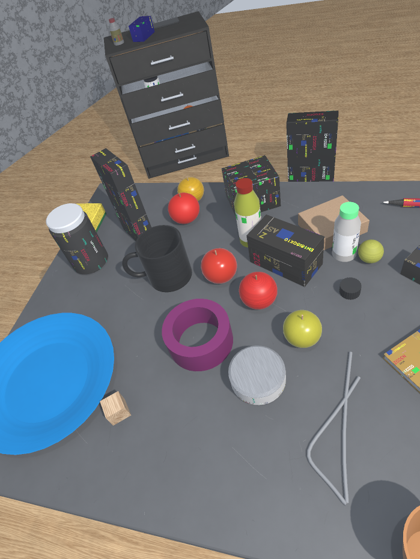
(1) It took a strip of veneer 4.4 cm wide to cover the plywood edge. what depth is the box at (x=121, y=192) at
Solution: Approximately 74.8 cm.
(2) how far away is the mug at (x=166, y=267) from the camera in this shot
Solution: Approximately 71.3 cm.
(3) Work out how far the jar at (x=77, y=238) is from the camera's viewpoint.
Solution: Approximately 75.6 cm.
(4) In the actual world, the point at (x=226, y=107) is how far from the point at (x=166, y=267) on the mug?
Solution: Approximately 267.1 cm.
